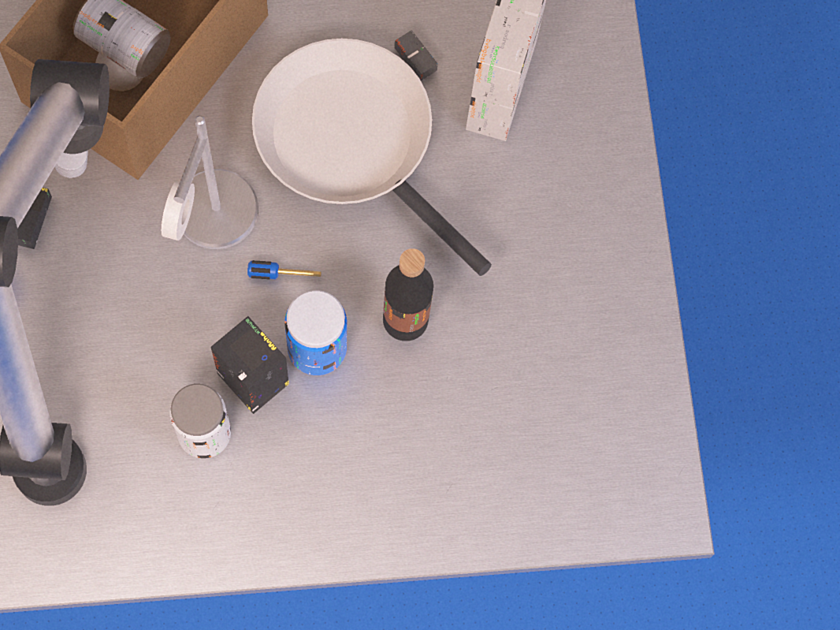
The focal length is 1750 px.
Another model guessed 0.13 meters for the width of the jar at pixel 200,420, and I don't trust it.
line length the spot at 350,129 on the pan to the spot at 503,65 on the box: 0.28 meters.
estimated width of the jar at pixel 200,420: 0.07 meters.
